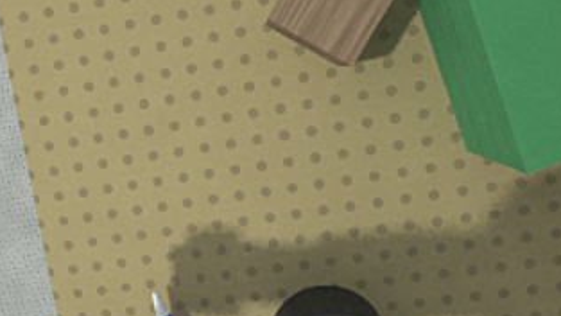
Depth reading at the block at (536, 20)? Close to 6.9 inches.
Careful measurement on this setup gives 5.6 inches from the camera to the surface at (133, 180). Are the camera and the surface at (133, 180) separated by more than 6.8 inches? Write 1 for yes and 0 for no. 0
